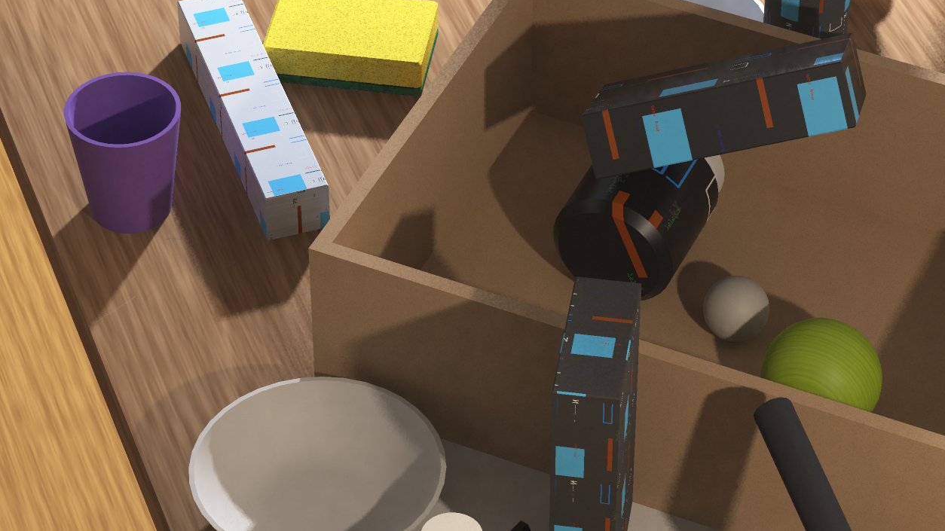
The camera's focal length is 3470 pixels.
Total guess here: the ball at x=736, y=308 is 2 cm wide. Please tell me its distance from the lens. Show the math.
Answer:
True size ≈ 3.9 cm
Edges: (703, 308), (769, 308)
Size in the image = 769 - 703 = 66 px
Depth = focal length · true size / size in the image = 3470 · 3.9 / 66 = 205.0 cm
